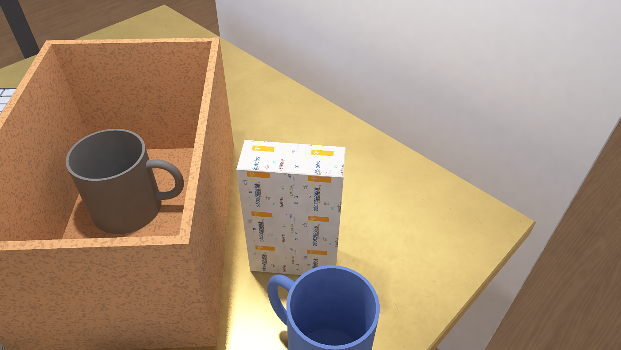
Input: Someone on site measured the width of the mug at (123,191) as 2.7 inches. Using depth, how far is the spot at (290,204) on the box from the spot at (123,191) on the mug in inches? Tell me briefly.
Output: It comes to 5.8 inches.
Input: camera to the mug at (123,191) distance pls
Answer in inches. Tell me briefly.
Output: Depth: 15.7 inches.
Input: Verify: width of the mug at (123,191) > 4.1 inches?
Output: no
